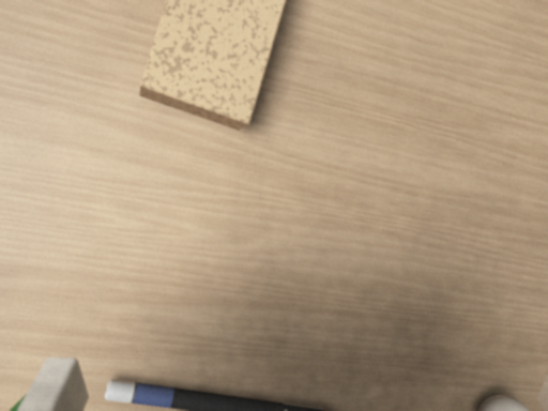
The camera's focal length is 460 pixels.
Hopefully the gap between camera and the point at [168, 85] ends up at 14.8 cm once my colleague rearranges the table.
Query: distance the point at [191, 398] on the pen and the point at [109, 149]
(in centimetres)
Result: 10.7 cm
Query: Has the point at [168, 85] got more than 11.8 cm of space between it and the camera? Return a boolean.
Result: true
